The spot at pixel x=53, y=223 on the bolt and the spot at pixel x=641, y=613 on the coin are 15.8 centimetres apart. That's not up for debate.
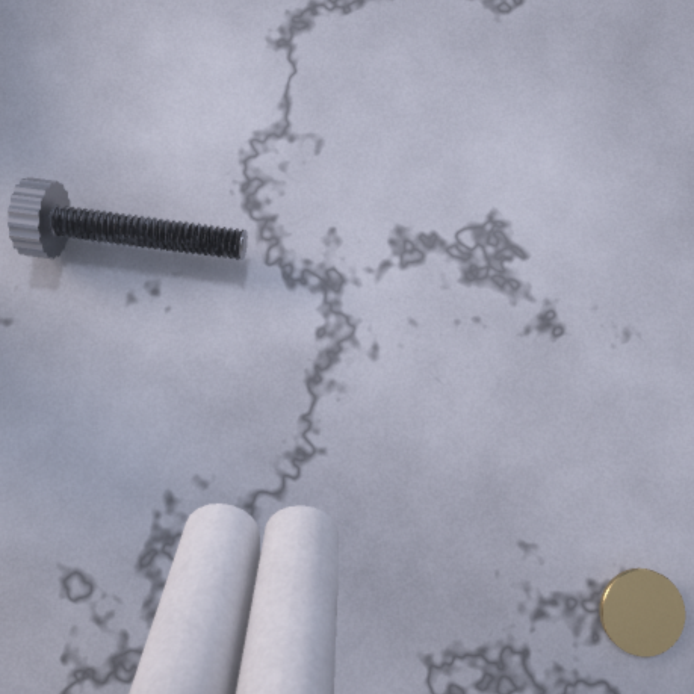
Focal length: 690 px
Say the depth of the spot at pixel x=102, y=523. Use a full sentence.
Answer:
The camera is separated from the spot at pixel x=102, y=523 by 15.6 centimetres.
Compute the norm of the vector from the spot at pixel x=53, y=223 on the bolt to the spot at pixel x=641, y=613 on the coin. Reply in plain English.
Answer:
Straight-line distance, the spot at pixel x=53, y=223 on the bolt to the spot at pixel x=641, y=613 on the coin: 15.8 centimetres.
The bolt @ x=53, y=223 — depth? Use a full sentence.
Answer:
Seen from the camera, the bolt @ x=53, y=223 lies at a depth of 15.2 centimetres.
